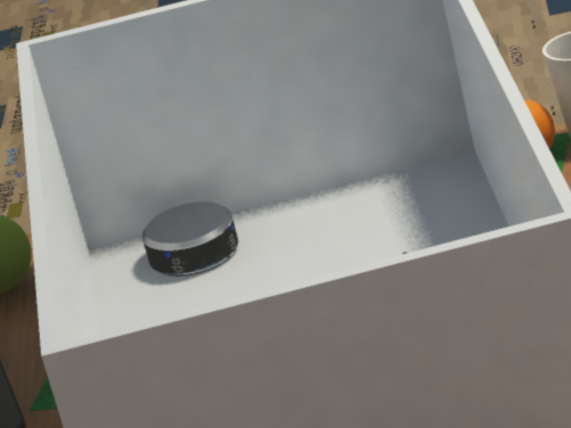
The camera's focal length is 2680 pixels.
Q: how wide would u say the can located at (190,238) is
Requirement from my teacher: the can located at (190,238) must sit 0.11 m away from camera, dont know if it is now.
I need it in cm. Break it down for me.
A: Distance from the camera ≈ 244.3 cm
Endpoints: (146, 251), (234, 226)
Size in pixels = √((234 − 146)² + (251 − 226)²) = 91 px
Actual size = distance from the camera × size in pixels / focal length = 244.3 × 91 / 2680 = 8.3 cm
